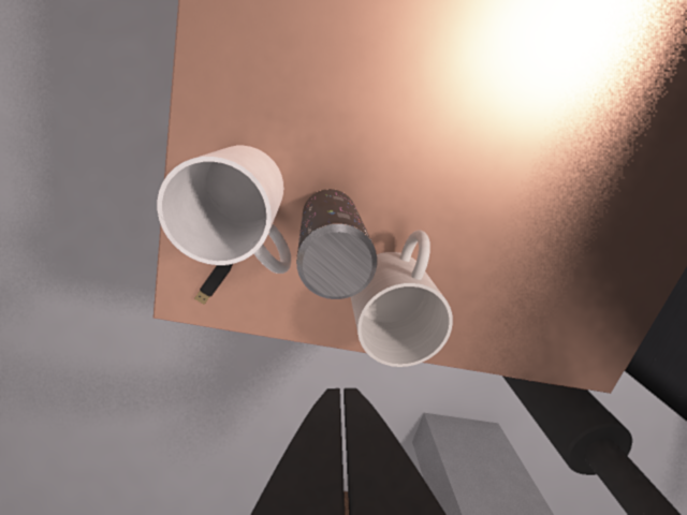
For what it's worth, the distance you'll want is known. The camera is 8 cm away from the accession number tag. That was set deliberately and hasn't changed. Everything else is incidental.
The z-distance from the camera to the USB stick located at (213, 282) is 37 cm.
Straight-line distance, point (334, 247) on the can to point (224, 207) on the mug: 16 cm.
